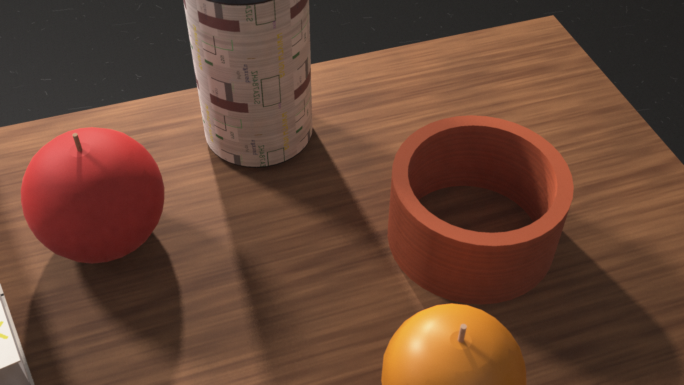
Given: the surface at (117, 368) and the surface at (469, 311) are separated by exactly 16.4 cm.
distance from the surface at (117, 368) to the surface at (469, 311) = 16.4 cm
